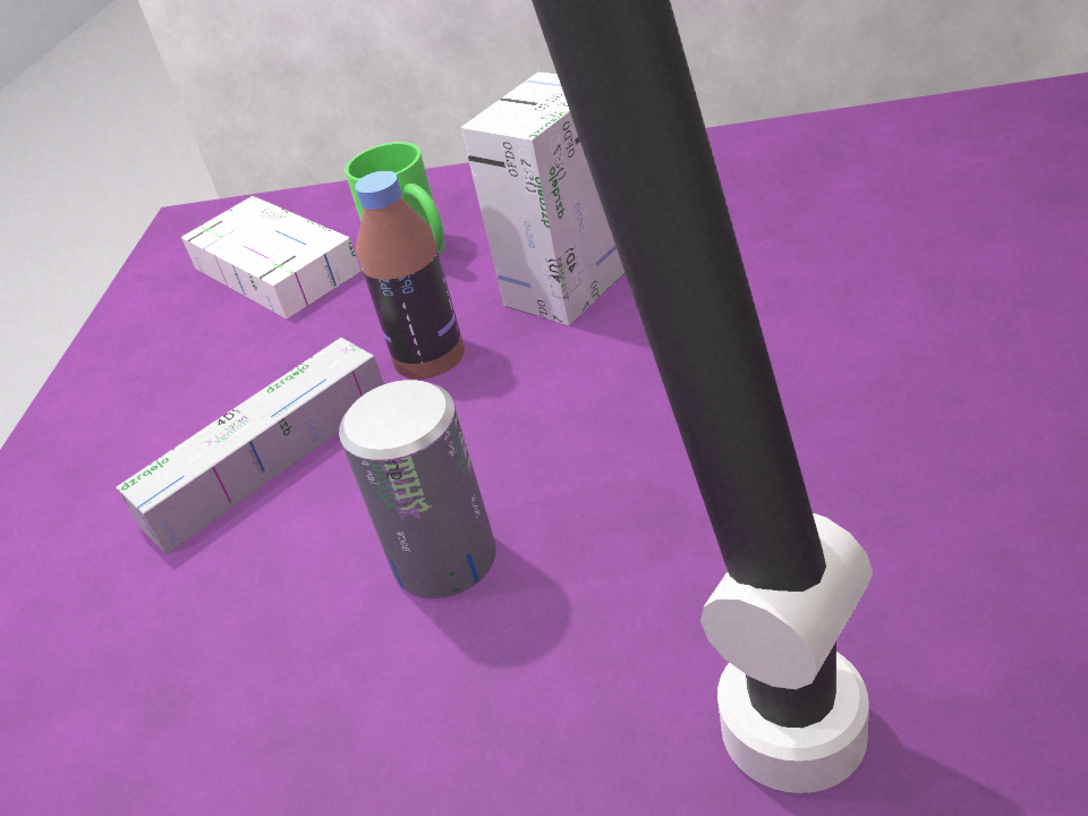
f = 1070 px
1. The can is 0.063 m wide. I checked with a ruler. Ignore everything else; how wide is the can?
0.063 m.
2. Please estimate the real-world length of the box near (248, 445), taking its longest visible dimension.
0.201 m.
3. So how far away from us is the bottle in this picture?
0.753 m.
